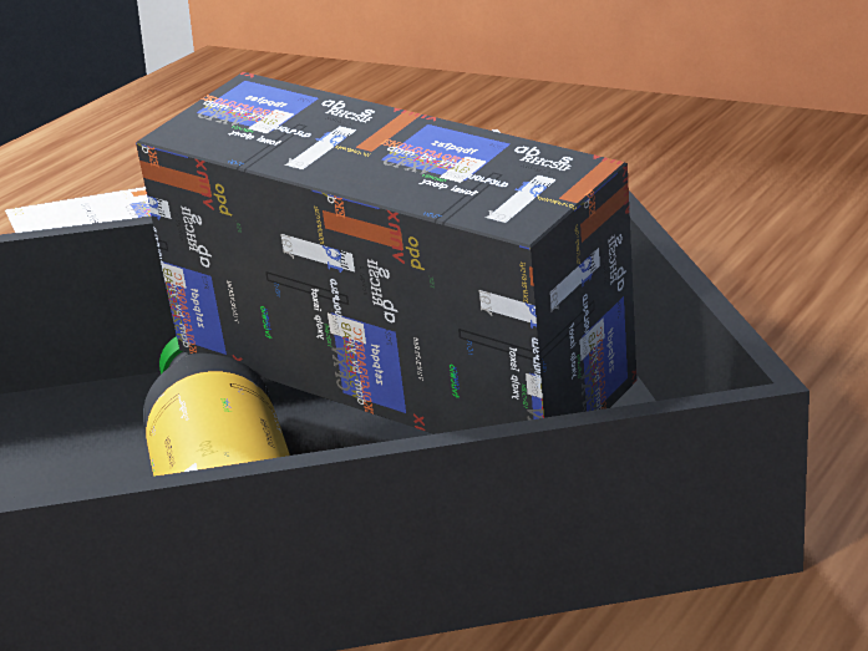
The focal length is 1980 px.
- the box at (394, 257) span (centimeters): 20
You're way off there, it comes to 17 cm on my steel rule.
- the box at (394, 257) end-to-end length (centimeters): 17
